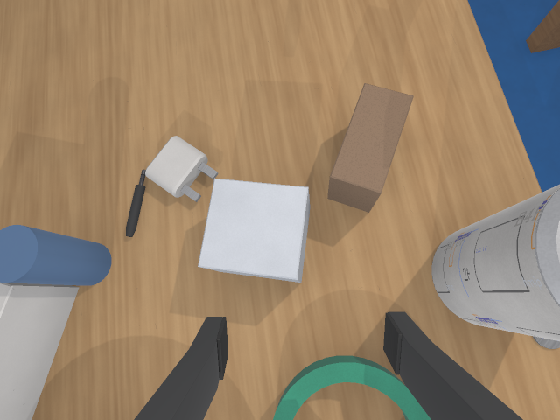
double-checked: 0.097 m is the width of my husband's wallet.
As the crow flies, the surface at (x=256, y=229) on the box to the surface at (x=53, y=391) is 0.195 m.
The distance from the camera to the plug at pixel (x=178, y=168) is 0.255 m.
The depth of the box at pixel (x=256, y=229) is 0.201 m.
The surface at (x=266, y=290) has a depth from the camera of 0.242 m.
